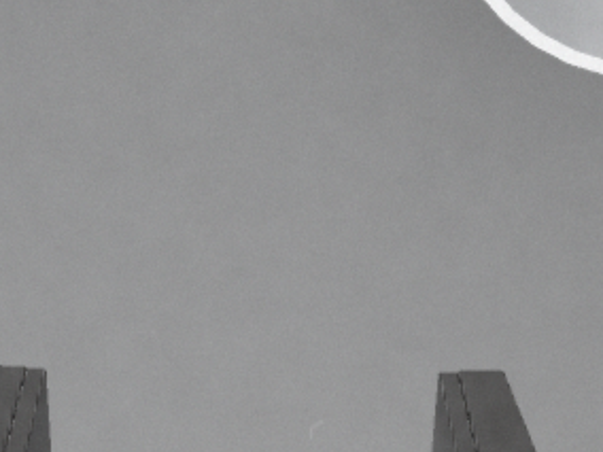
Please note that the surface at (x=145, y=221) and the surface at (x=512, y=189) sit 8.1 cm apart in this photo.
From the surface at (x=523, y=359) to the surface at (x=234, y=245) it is 7.3 cm.
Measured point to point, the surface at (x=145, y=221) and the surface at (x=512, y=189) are 8.1 cm apart.
